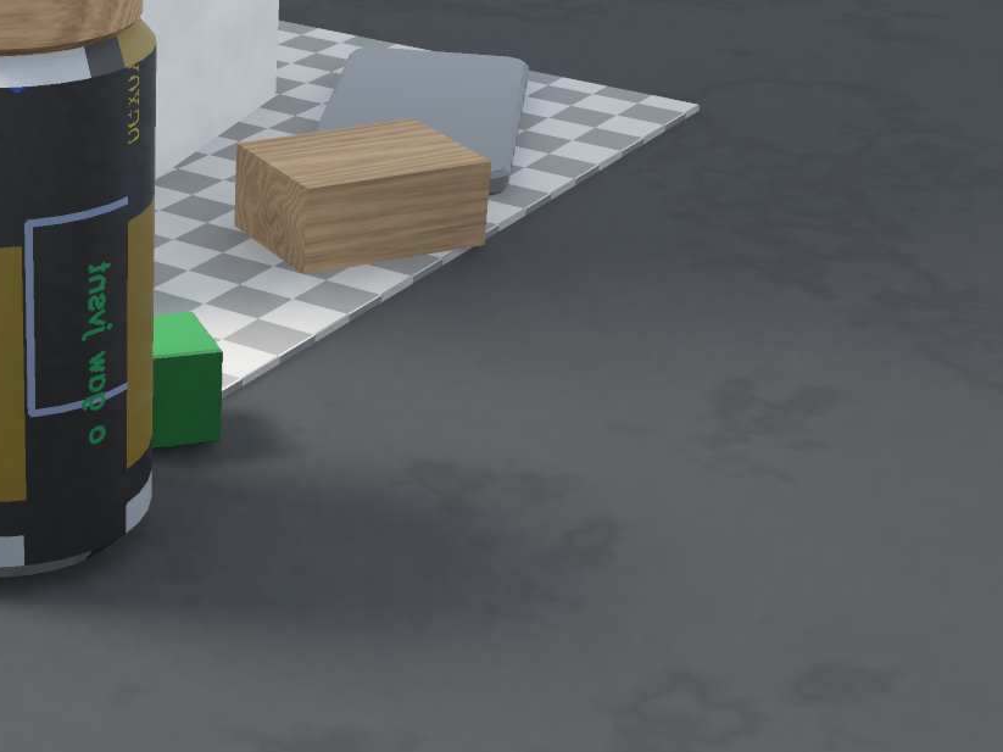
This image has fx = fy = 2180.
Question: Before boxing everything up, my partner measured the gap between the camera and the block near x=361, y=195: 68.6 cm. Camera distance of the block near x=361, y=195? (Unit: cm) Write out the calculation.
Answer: Depth ≈ 68.6 cm, as given
There's nothing to calculate: the depth is 68.6 cm.
